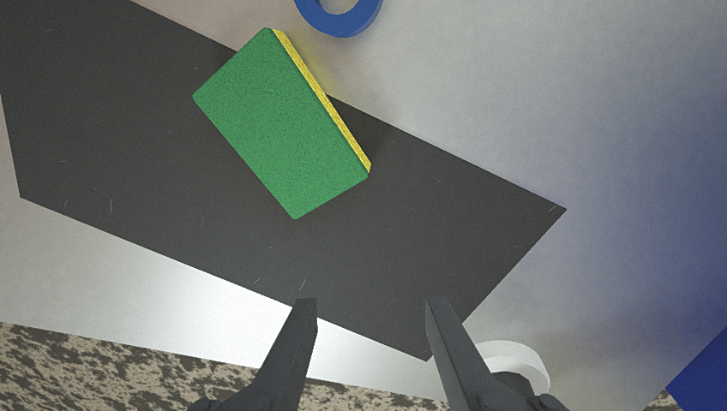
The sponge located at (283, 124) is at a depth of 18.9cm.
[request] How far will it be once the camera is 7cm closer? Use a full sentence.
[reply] Going by the figure you gave, it's 11.9cm.
